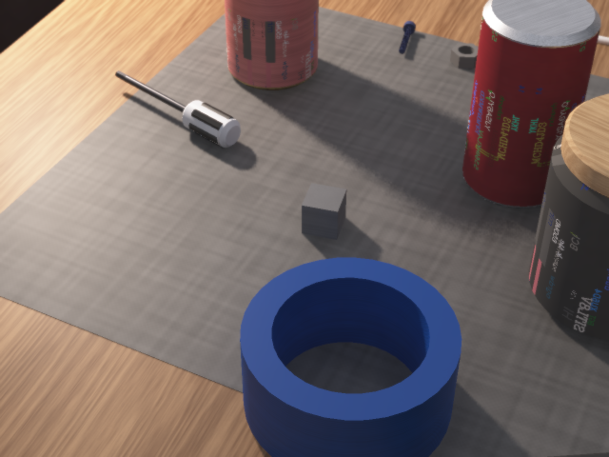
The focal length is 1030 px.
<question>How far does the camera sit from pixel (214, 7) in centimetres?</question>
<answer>83.1 centimetres or so.</answer>
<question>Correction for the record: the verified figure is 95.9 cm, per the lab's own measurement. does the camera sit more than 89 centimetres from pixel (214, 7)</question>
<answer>yes</answer>
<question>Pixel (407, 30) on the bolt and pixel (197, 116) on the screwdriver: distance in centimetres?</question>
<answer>I get 23 centimetres.</answer>
